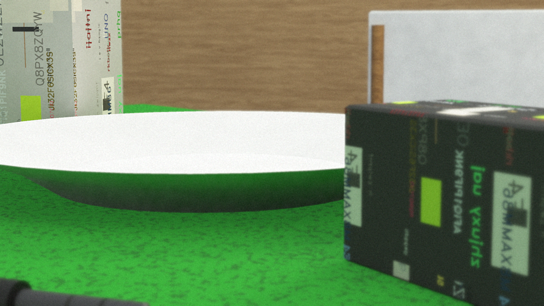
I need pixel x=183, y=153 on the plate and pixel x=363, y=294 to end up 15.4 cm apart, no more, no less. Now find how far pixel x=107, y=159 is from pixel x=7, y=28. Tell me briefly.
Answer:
Around 9.5 cm.
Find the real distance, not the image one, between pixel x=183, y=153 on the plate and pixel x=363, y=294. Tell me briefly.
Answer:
Roughly 22.6 cm.
